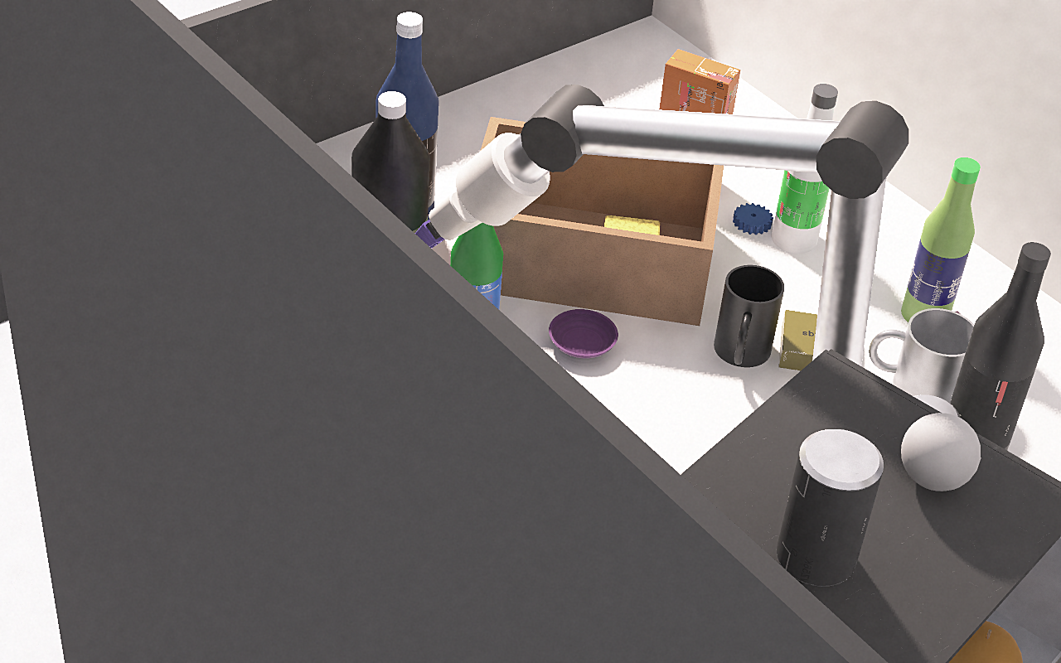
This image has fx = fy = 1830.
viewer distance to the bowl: 2.2 metres
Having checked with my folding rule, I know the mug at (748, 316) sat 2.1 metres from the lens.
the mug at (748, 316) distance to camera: 2.1 metres
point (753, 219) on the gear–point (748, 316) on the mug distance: 0.3 metres
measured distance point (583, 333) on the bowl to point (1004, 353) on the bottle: 0.5 metres
